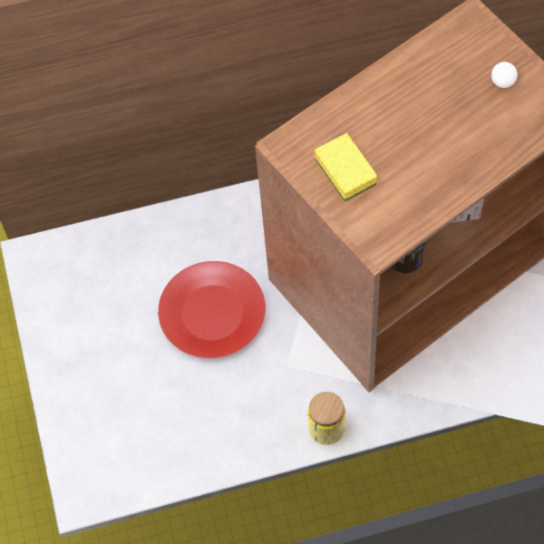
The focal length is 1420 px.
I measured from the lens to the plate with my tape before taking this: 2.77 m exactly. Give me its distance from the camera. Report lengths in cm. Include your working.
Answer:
Distance from the camera: about 277.0 cm (from the question)
So the depth is 277.0 cm.
